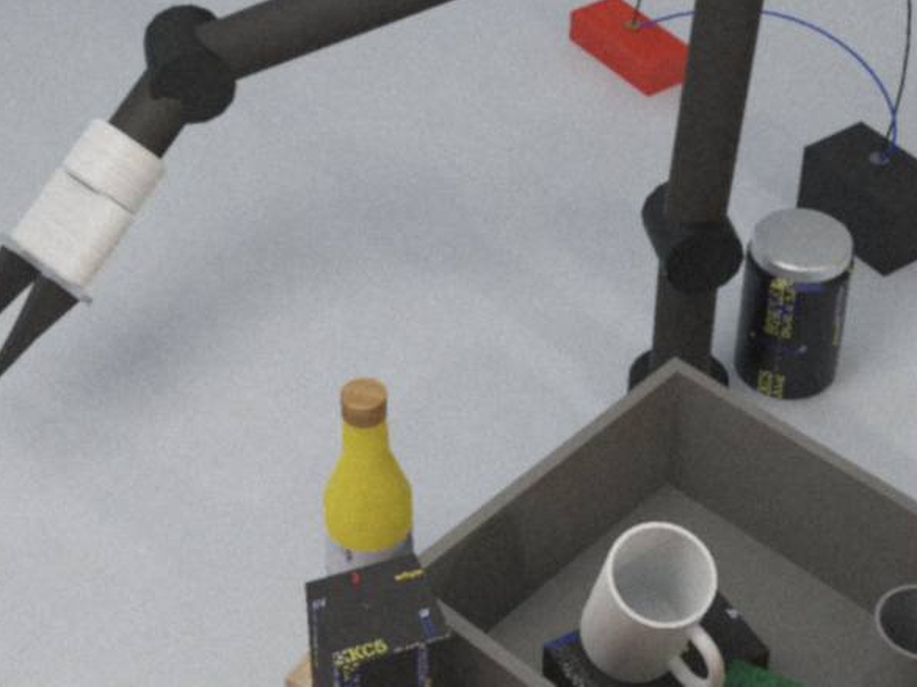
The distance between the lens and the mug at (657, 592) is 1.33 m.
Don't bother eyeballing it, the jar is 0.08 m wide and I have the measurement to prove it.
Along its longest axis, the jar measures 0.15 m.
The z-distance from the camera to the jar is 1.48 m.
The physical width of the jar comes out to 0.08 m.
